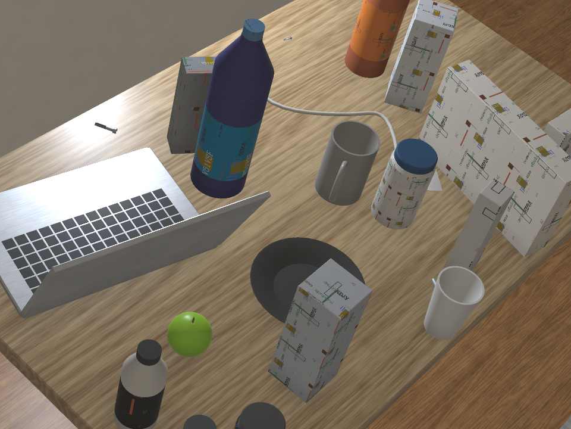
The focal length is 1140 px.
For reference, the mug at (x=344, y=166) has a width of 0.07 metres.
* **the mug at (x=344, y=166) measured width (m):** 0.07
